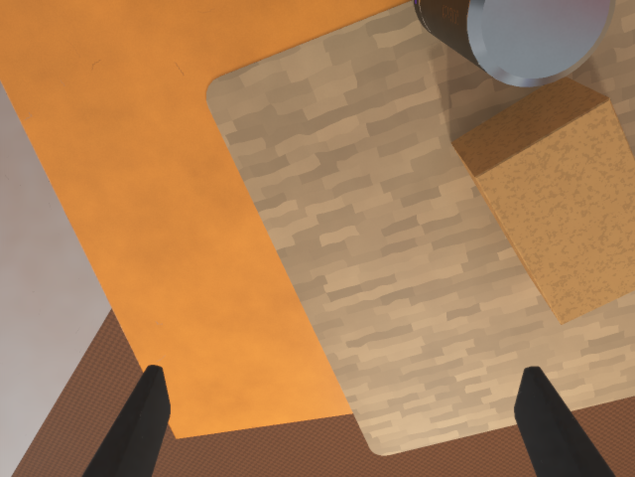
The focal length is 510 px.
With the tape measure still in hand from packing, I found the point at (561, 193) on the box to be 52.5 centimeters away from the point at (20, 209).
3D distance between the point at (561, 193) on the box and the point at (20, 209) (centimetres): 52.5
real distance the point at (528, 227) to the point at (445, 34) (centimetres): 12.1
